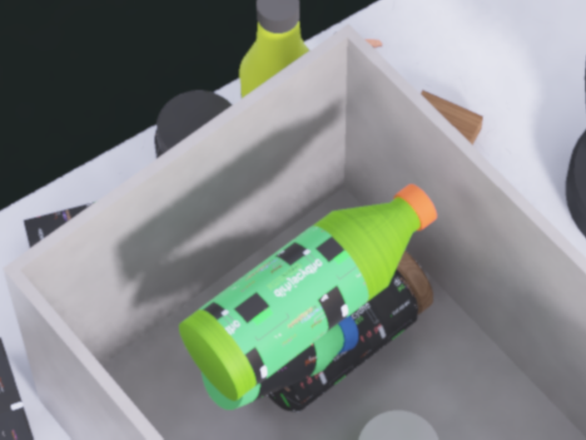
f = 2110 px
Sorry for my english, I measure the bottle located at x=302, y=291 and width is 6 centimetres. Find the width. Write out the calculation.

True size ≈ 6.0 cm (your figure)
There's nothing to calculate: the width is 6.0 cm.
